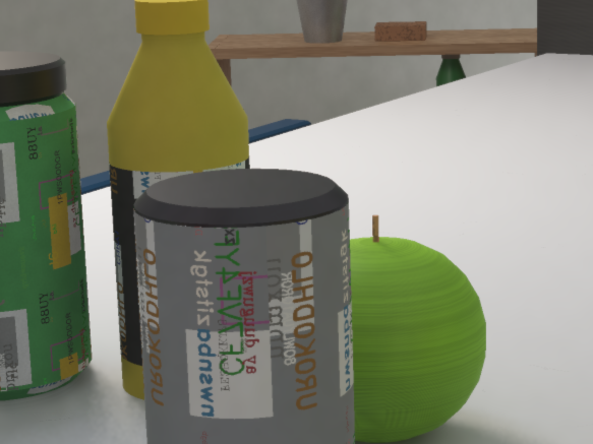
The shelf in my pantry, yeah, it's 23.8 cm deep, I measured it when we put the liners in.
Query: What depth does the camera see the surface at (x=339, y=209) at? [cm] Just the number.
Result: 47.1
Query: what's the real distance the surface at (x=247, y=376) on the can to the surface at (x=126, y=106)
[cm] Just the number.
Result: 20.6
